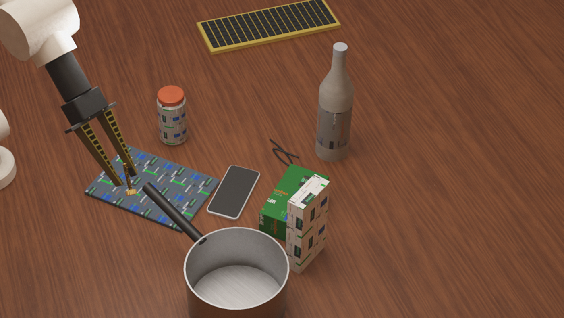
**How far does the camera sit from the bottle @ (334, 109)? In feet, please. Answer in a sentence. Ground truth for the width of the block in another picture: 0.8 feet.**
The depth of the bottle @ (334, 109) is 6.9 feet.

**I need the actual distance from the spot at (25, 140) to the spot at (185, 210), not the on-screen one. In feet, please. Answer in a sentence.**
A string stretched from the spot at (25, 140) to the spot at (185, 210) would measure 1.4 feet.

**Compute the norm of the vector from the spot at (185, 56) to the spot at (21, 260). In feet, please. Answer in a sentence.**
Going straight from the spot at (185, 56) to the spot at (21, 260) covers 2.4 feet.

